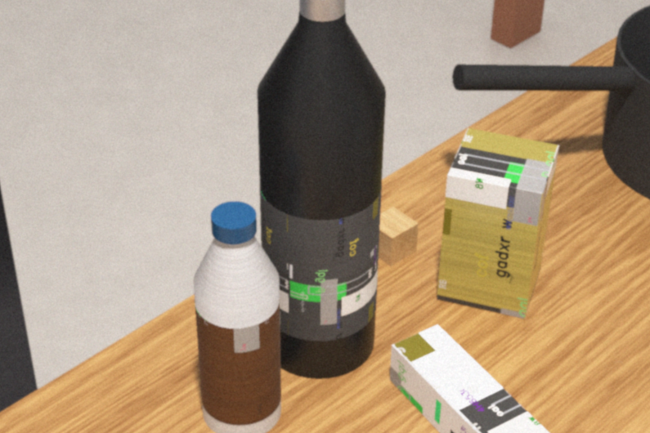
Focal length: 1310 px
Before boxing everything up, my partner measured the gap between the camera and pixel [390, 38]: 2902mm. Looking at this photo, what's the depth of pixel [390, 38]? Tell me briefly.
2902mm.

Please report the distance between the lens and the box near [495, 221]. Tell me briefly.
That's 1006mm.

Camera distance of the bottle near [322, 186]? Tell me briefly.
The depth is 887mm.

